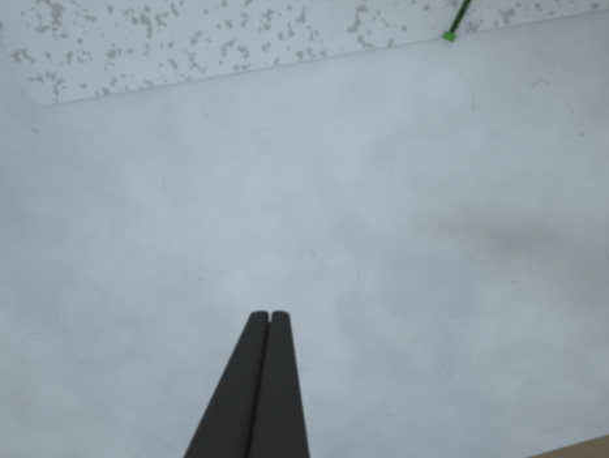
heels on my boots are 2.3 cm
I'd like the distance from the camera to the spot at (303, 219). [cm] approximately 21.7cm
